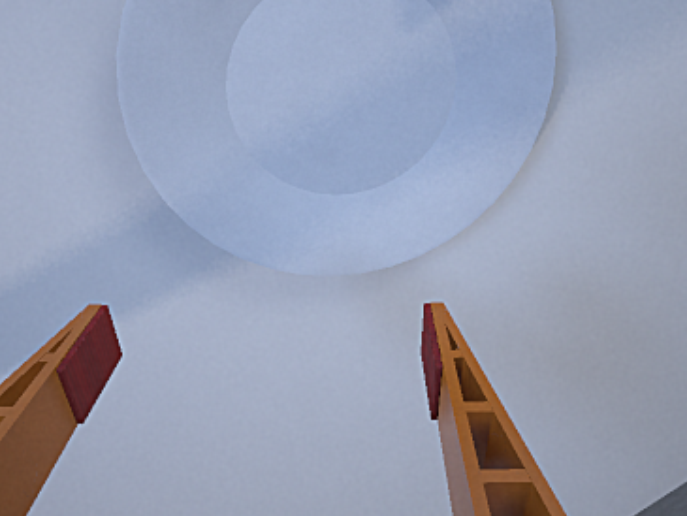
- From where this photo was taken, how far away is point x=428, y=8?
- approx. 219 mm
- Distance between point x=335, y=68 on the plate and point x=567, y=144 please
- approx. 135 mm
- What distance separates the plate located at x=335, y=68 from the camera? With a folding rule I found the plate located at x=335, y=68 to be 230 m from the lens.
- Roughly 229 mm. The 230 m figure must have the wrong number or unit.
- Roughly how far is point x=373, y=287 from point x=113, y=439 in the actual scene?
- approx. 207 mm
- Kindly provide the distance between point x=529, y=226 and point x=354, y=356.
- approx. 142 mm
